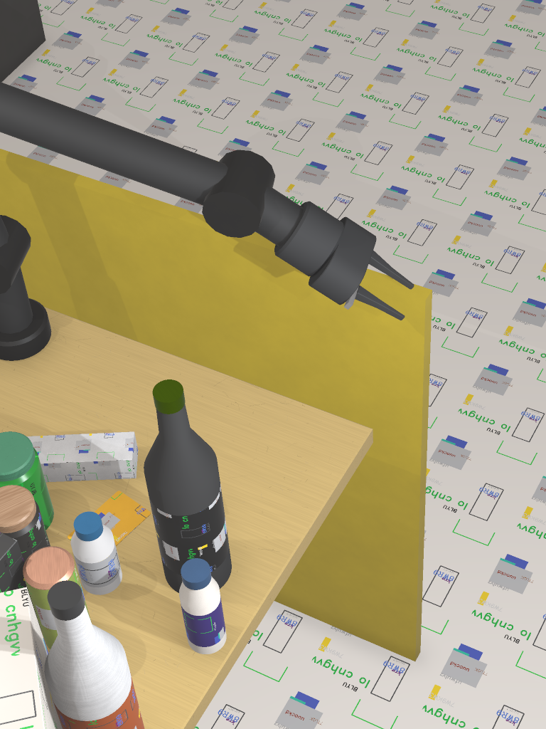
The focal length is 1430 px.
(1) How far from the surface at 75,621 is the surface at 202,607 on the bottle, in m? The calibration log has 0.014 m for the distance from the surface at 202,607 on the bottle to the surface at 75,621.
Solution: I think there's been a mix-up: it looks like 0.25 m, not 0.014 m.
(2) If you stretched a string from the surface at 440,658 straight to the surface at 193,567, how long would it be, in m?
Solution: ~0.98 m
